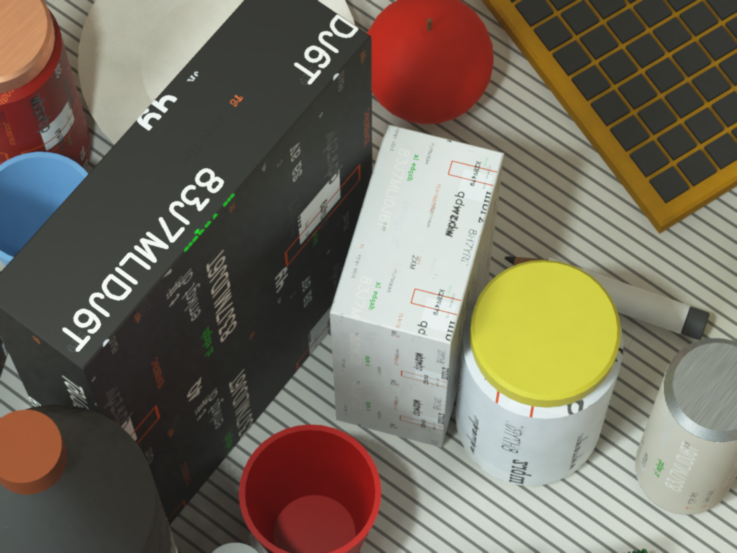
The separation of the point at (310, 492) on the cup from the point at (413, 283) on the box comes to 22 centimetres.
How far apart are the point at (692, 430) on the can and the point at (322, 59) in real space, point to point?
33.2 centimetres
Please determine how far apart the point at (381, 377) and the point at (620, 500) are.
20.4 centimetres
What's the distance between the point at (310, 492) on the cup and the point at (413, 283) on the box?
22 centimetres
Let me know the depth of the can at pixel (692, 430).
132.1 centimetres
